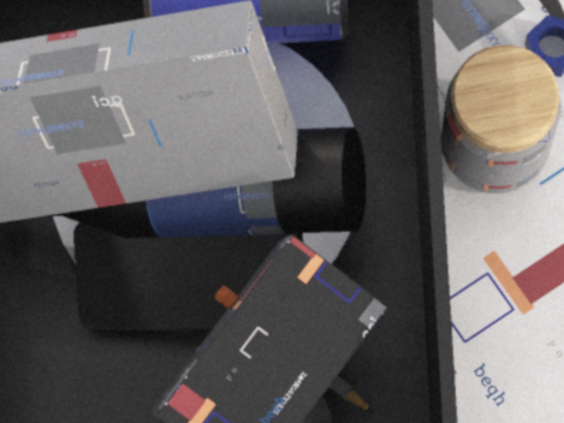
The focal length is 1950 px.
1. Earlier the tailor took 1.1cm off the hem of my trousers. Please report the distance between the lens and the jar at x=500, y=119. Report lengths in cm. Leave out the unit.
112.9
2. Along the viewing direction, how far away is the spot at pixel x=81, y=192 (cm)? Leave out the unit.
109
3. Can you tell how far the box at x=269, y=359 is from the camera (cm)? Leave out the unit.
103.9
